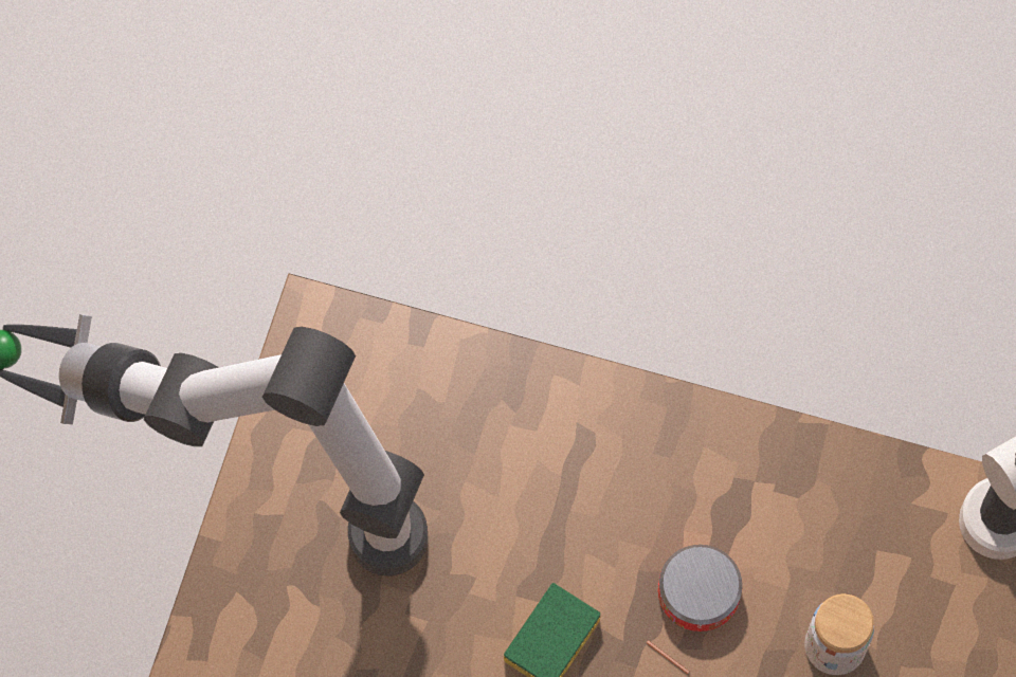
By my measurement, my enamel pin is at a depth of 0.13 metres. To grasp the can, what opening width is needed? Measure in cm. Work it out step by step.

Depth ≈ 287.9 cm
Edge pixels: (658, 588), (741, 588)
Apparent size = 741 - 658 = 83 px
Focal length ≈ 2820 px
Real size = depth * apparent size / focal length = 287.9 * 83 / 2820 = 8.5 cm
